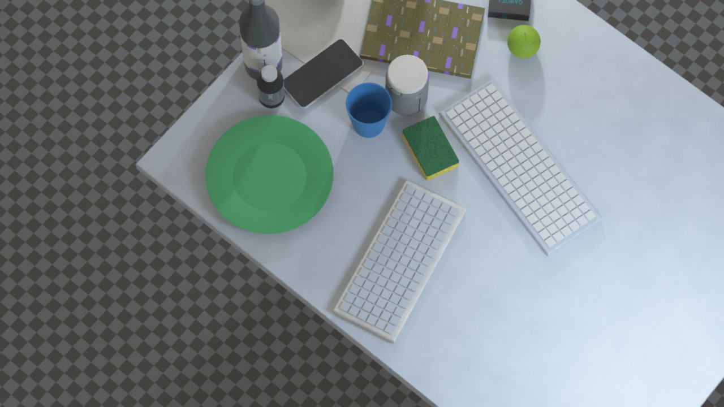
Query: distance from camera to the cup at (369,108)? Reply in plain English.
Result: Its depth is about 12.3 feet.
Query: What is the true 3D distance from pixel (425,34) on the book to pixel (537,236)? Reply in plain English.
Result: Approximately 1.6 feet.
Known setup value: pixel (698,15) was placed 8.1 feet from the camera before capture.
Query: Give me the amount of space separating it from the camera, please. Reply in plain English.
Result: It's 8.1 feet.
